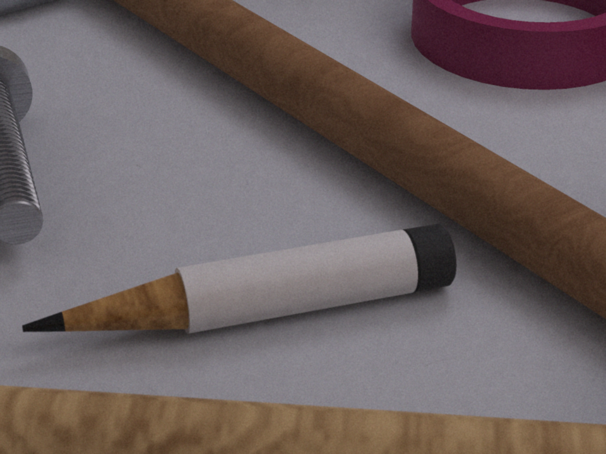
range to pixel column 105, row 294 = 415 mm
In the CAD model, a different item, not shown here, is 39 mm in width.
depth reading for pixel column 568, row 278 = 401 mm
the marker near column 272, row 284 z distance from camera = 394 mm
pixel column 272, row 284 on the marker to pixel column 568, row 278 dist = 85 mm
